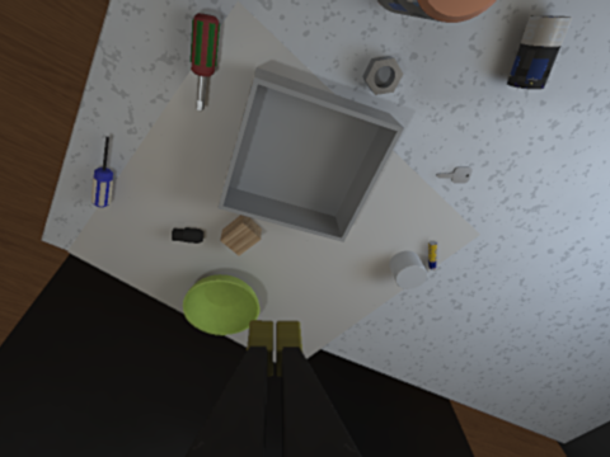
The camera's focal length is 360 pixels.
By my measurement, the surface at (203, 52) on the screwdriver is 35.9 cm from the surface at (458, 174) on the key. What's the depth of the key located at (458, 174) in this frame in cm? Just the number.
51.2
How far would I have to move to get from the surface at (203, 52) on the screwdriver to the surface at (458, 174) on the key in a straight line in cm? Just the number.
35.9
